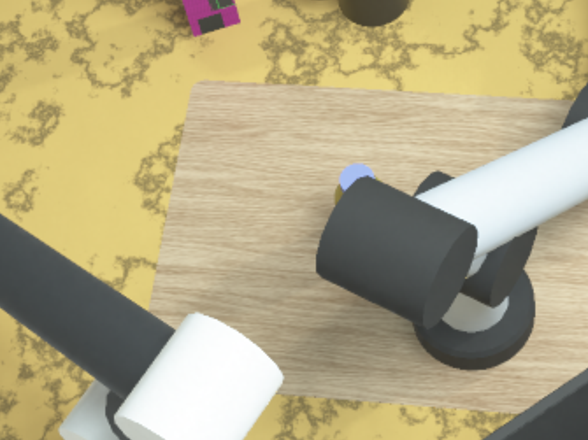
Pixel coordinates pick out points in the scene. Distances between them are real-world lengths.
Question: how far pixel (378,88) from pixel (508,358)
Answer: roughly 1 foot

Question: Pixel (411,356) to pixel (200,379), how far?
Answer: It's about 1.3 feet.

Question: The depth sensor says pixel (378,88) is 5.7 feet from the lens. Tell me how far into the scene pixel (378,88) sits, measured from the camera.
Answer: You said it's 5.7 feet.

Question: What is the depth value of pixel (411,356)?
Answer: Depth: 5.3 feet.

